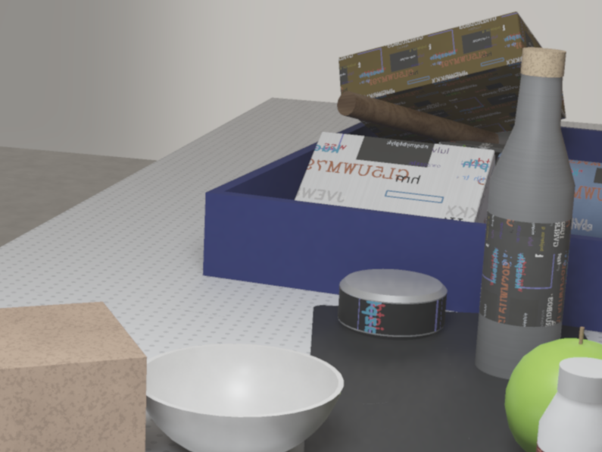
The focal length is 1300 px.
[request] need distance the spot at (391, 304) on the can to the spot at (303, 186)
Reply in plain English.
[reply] The spot at (391, 304) on the can and the spot at (303, 186) are 230 mm apart.
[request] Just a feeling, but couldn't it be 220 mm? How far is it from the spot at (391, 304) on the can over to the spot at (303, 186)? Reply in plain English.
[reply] Between the spot at (391, 304) on the can and the spot at (303, 186), the distance is 230 mm.
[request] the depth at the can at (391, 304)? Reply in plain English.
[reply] The range from the camera to the can at (391, 304) is 983 mm.
